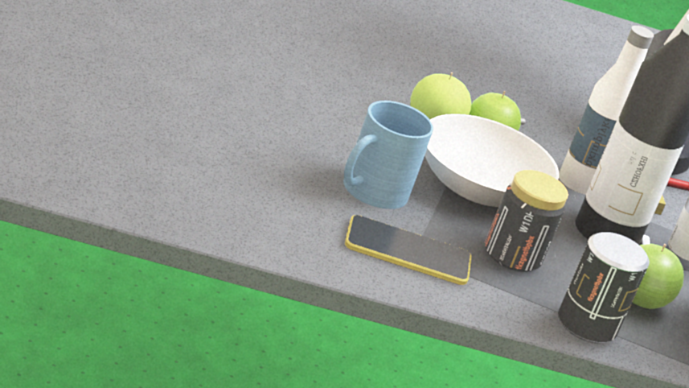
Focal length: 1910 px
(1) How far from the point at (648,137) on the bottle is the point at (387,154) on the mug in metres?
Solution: 0.32m
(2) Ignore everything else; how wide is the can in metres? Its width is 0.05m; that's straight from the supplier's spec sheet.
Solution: 0.05m
